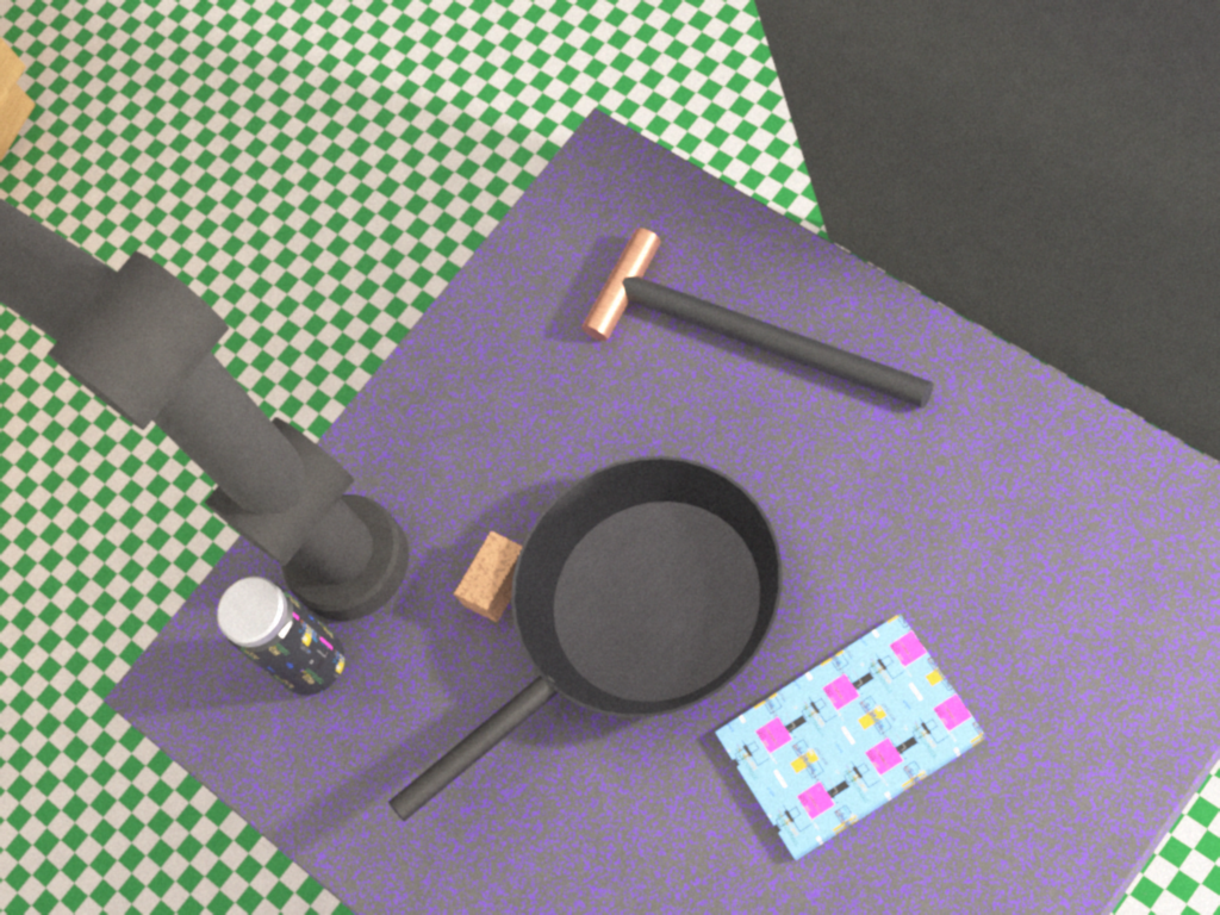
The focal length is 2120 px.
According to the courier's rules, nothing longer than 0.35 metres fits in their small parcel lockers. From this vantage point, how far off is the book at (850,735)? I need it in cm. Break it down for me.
Actual size ≈ 12.7 cm
Edge pixels: (810, 672), (890, 797)
Size in the image = sqrt((890 - 810)^2 + (797 - 672)^2) = 148 px
Distance = focal length * actual size / size in the image = 2120 * 12.7 / 148 = 181.9 cm
